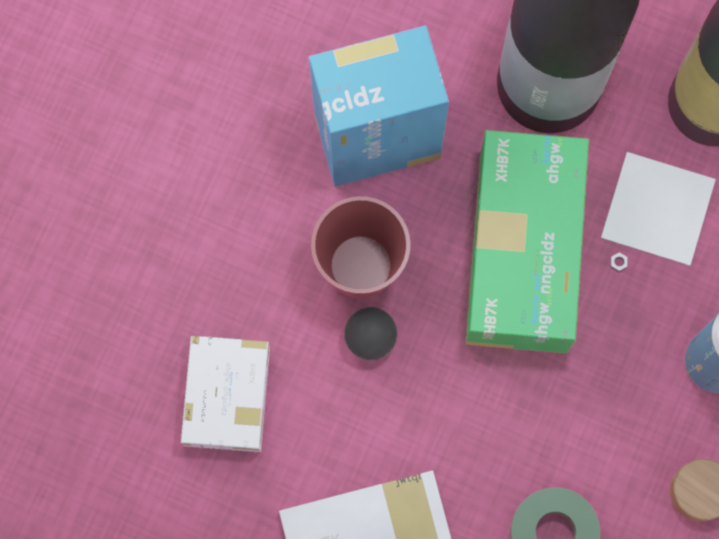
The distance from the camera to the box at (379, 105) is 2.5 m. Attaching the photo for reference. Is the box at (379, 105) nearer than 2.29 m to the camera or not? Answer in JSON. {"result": false}
